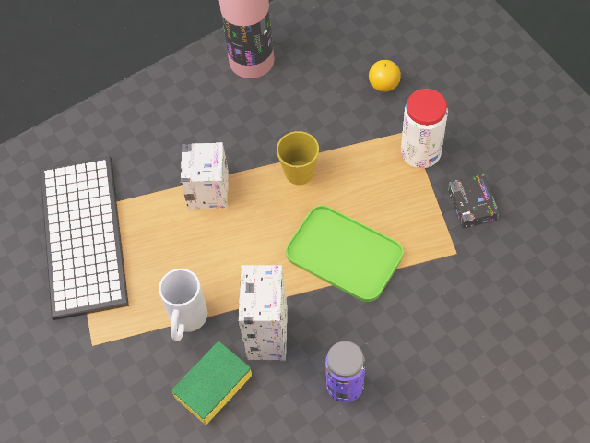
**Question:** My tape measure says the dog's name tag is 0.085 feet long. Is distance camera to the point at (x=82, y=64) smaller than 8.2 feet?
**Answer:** no

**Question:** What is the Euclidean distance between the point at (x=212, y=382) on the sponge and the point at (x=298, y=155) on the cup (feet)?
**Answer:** 1.5 feet

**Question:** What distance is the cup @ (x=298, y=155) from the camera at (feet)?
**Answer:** The camera is 5.9 feet from the cup @ (x=298, y=155).

